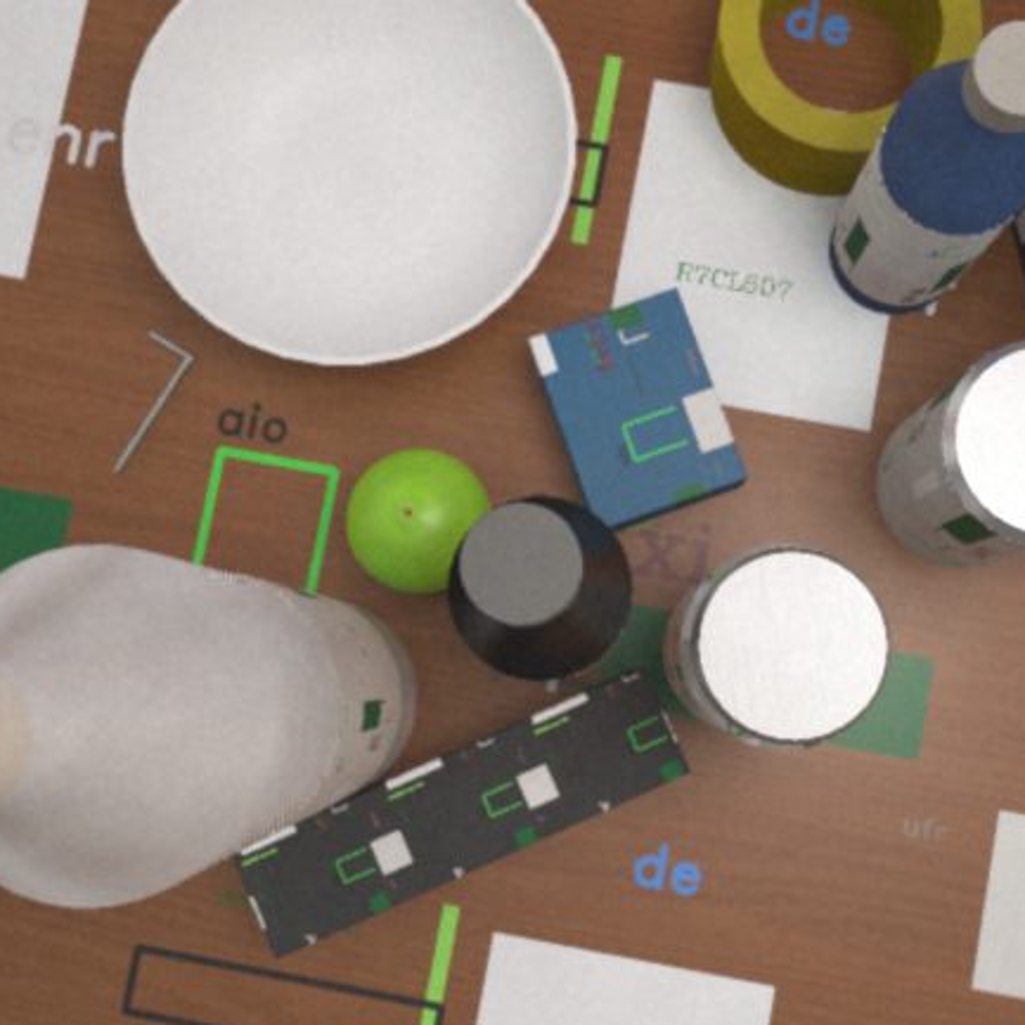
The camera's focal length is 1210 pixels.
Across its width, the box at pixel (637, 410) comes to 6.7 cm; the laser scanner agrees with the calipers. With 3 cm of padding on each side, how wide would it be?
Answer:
12.7 cm.
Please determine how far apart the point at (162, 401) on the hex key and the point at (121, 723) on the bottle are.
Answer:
31.3 cm.
